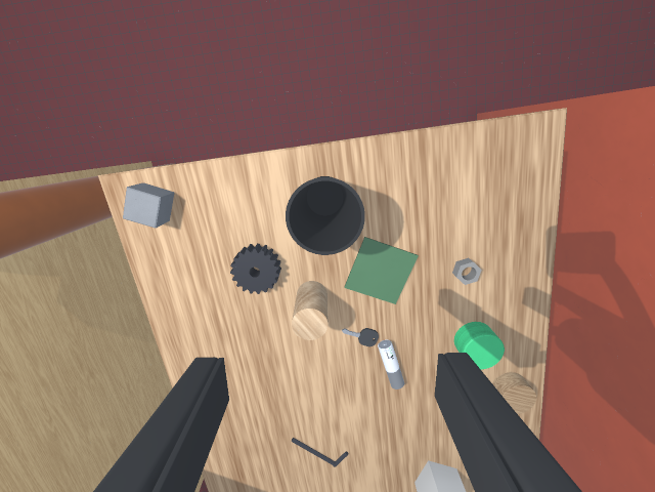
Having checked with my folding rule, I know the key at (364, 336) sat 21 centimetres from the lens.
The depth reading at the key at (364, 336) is 21 centimetres.
